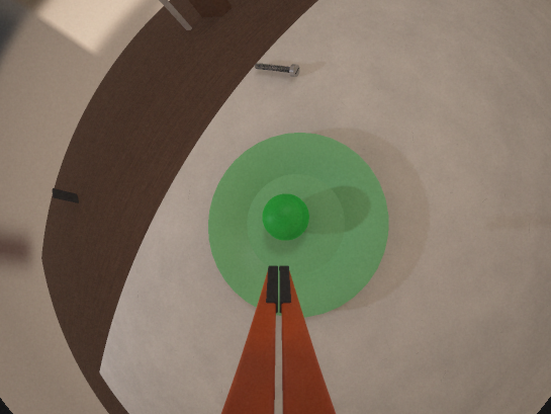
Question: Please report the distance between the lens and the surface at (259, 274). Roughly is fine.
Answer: 18 cm

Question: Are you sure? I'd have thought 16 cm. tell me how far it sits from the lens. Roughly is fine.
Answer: 18 cm

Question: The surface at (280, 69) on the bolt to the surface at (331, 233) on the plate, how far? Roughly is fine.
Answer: 18 cm

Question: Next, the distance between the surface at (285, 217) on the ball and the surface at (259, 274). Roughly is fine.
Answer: 7 cm

